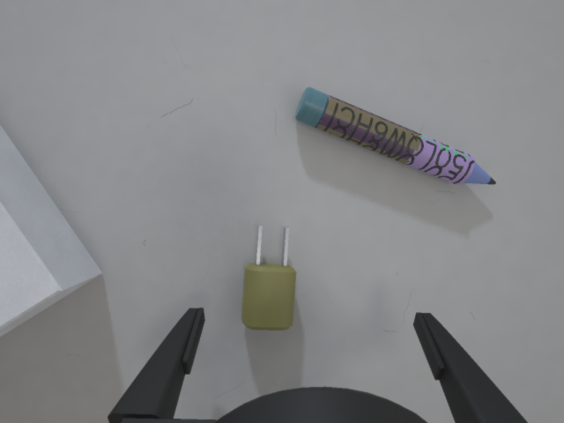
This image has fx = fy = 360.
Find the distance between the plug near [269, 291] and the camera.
157 millimetres

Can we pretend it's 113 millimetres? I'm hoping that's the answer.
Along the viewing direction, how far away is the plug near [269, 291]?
157 millimetres

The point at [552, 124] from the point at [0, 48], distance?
293 millimetres

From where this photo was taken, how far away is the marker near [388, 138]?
176 millimetres

